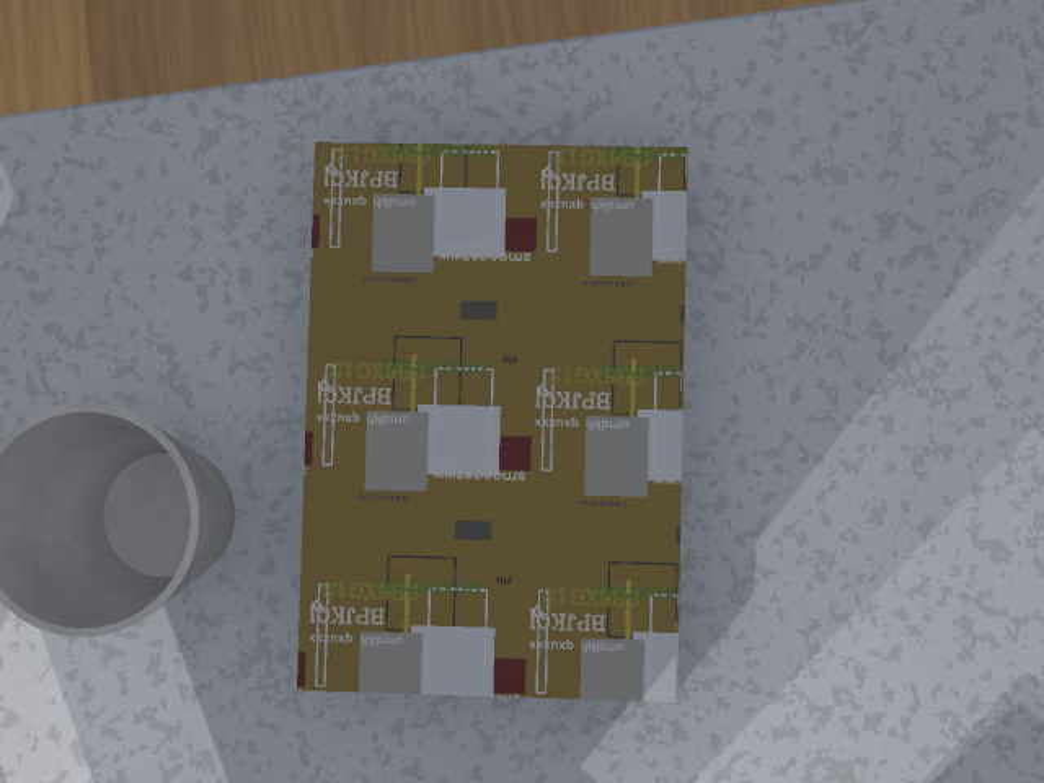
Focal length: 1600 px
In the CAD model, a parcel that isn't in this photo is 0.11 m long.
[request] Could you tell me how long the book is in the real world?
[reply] About 0.22 m.
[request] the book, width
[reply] About 0.15 m.
